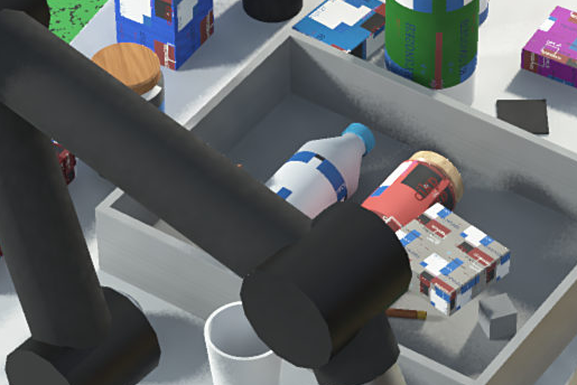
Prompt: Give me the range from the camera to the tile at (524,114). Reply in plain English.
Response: Looks like 3.05 m.

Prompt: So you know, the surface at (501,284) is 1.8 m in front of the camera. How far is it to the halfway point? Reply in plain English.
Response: Going by the figure you gave, it's 0.9 m.

